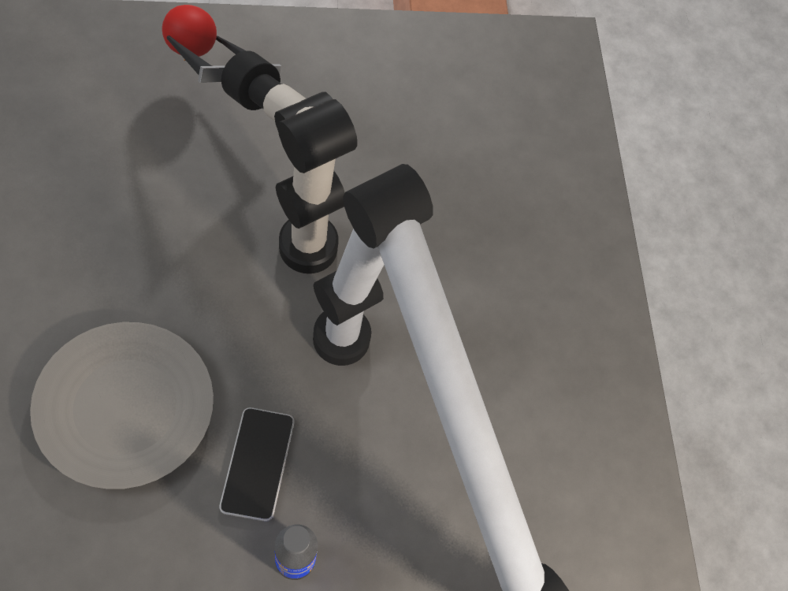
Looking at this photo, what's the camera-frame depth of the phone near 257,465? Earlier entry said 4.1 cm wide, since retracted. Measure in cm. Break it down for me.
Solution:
Physical size ≈ 7.0 cm
Opposite edges: (230, 458), (283, 470)
Apparent size = sqrt((283 - 230)^2 + (470 - 458)^2) = 54 px
Focal length ≈ 960 px
Distance = focal length * physical size / apparent size = 960 * 7.0 / 54 = 124.4 cm
